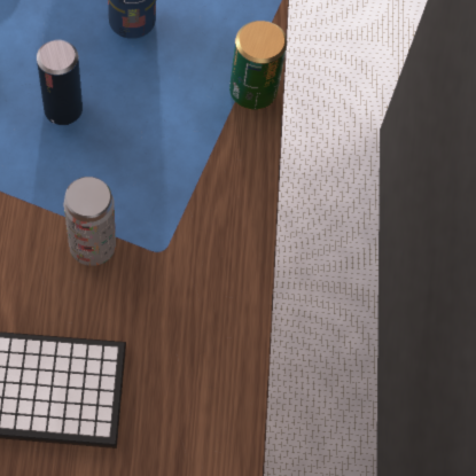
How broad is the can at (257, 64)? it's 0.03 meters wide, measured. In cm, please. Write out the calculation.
True span ≈ 3.0 cm (from the question)
Answer: 3.0 cm
